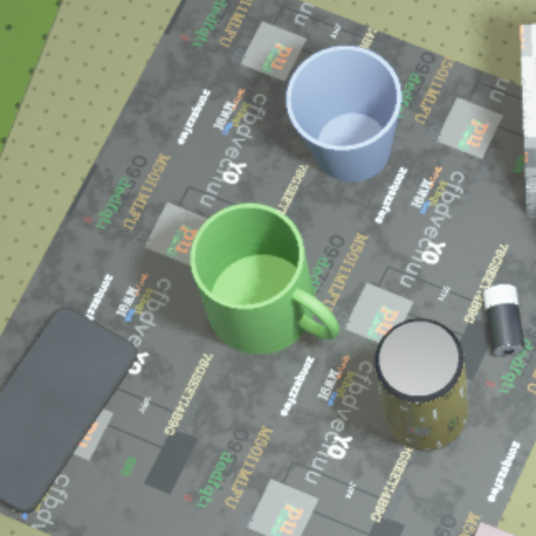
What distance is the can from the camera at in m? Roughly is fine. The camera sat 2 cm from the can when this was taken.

Roughly 2m. The 2 cm figure must have the wrong number or unit.

